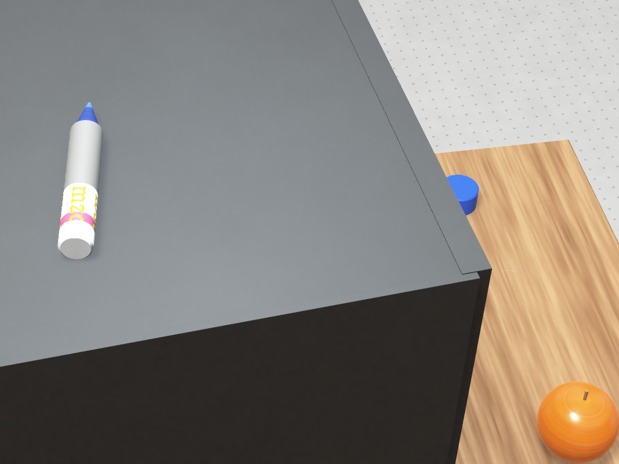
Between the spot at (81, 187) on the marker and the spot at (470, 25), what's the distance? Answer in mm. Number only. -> 2524
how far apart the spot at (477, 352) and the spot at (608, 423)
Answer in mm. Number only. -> 142
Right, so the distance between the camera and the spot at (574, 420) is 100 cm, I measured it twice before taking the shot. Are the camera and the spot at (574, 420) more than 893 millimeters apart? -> Yep
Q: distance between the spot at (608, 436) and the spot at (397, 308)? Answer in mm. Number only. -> 515
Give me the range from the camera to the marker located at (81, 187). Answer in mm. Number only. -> 552
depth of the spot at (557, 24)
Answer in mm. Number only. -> 3035
